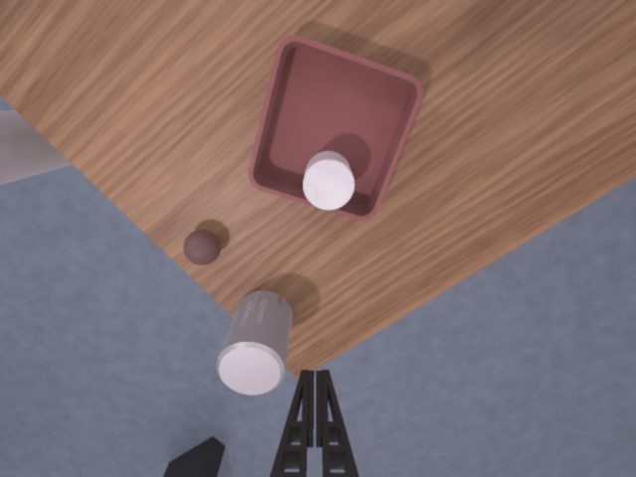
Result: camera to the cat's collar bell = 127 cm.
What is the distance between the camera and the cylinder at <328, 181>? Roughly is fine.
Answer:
34 cm
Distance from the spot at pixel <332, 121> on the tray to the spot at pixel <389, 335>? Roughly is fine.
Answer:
113 cm
